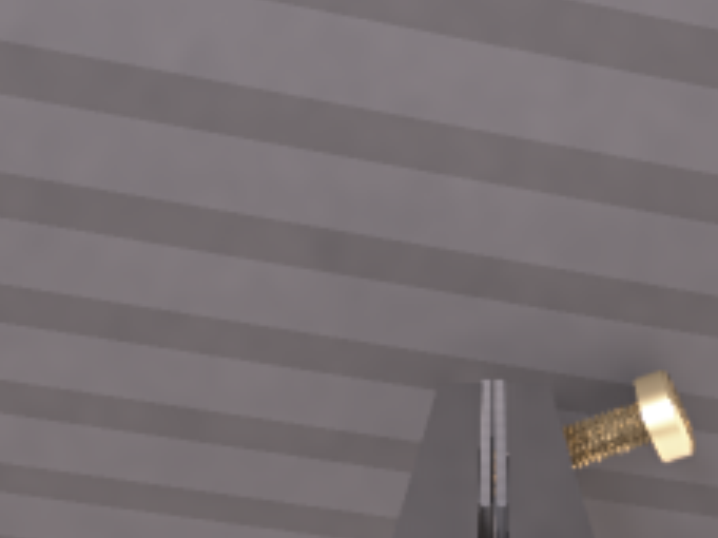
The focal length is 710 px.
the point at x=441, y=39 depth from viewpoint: 4.1 inches
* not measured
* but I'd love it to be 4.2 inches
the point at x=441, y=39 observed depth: 4.1 inches
